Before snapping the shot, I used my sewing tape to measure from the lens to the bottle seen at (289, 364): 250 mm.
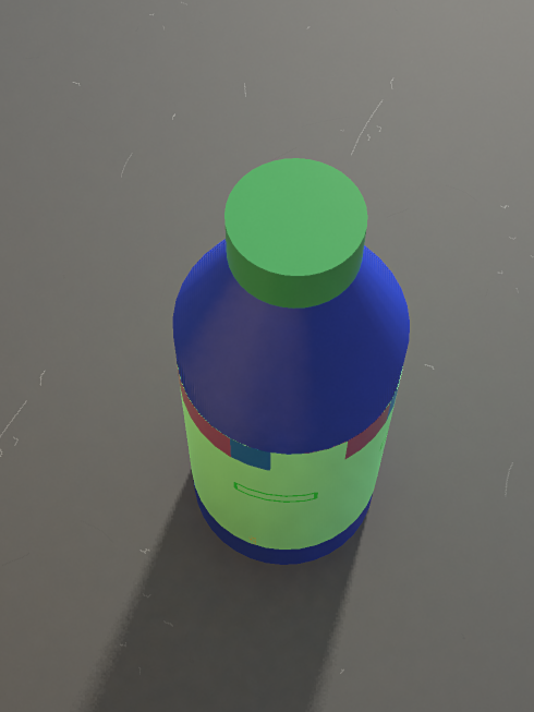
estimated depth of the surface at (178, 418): 373 mm
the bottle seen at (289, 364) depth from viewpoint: 250 mm
